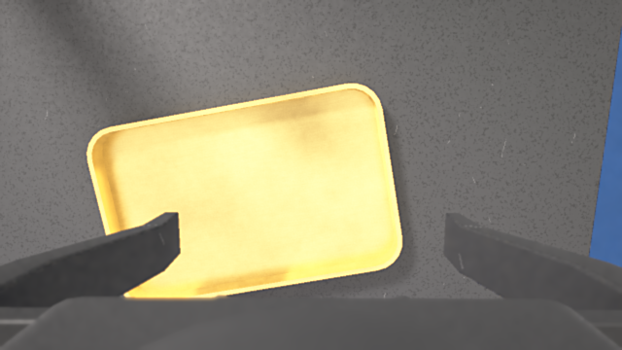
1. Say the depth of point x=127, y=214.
I'd estimate 0.431 m.
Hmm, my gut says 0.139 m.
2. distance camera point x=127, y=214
That's 0.431 m.
